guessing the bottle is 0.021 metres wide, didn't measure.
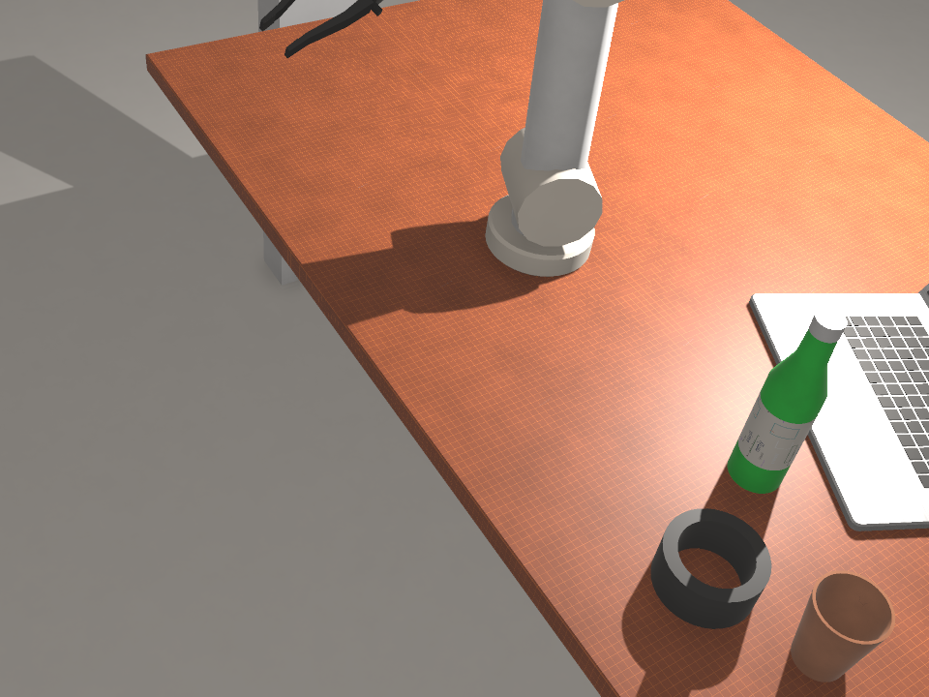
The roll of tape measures 0.1 metres across.
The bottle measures 0.059 metres across.
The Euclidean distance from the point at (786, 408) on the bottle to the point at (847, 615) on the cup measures 0.201 metres.
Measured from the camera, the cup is 0.995 metres away.
